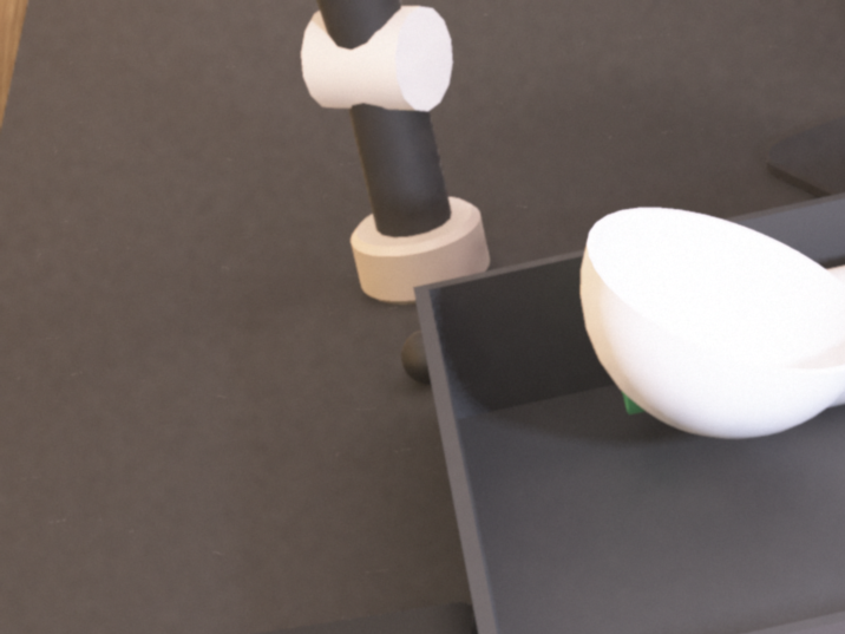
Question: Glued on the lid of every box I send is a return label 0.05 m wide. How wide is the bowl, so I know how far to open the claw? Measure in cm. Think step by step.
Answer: Depth ≈ 136.4 cm
Edges: (583, 262), (842, 392)
Span in the image = √((842 - 583)² + (392 - 262)²) = 290 px
Focal length ≈ 3110 px
Real span = depth × span in the image / focal length = 136.4 × 290 / 3110 = 12.7 cm
